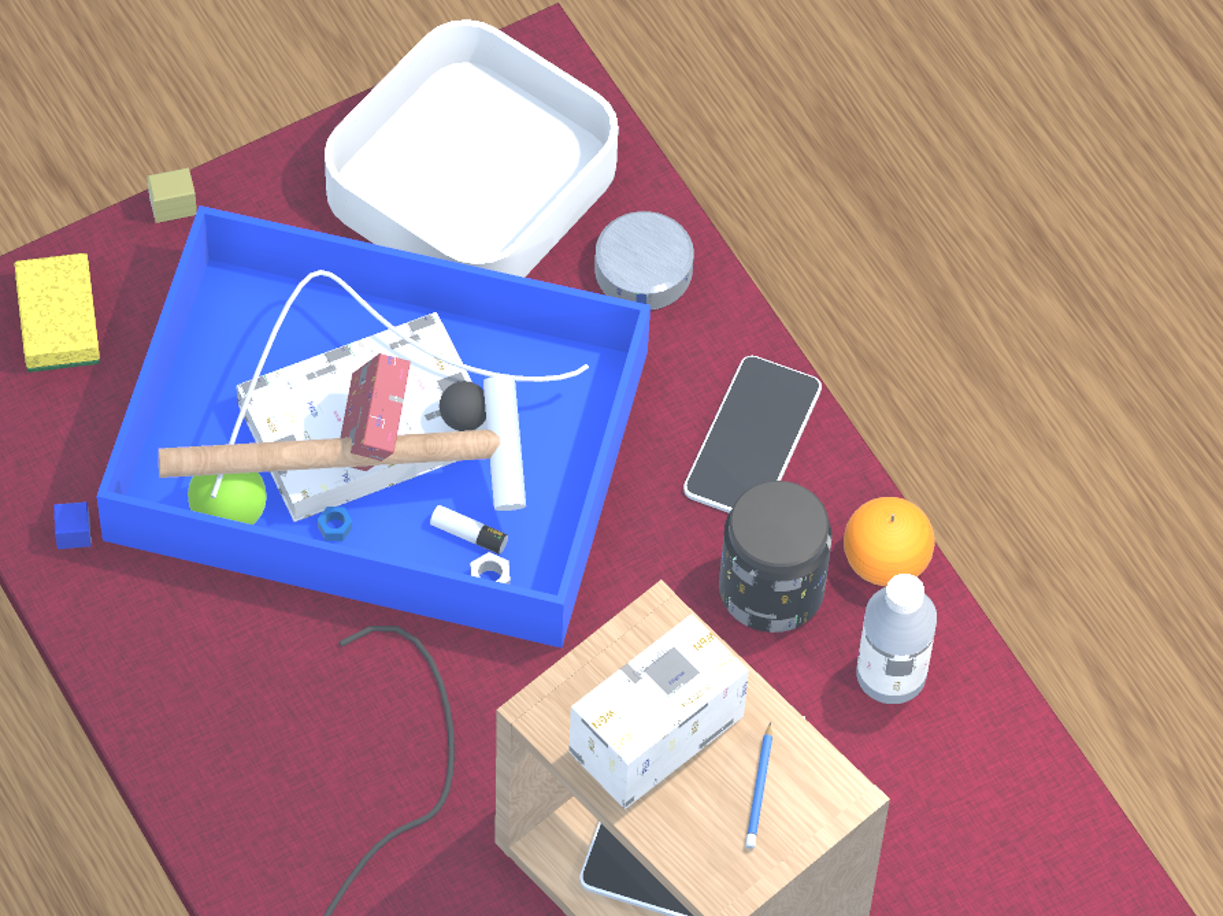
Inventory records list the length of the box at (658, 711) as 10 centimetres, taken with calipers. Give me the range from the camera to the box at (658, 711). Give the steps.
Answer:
Physical size ≈ 10.0 cm, as given
Endpoints: (585, 767), (730, 654)
Size in the image = √((730 − 585)² + (767 − 654)²) = 184 px
Focal length ≈ 4580 px
Distance from the camera = focal length × physical size ÷ size in the image = 4580 × 10.0 ÷ 184 = 248.9 cm
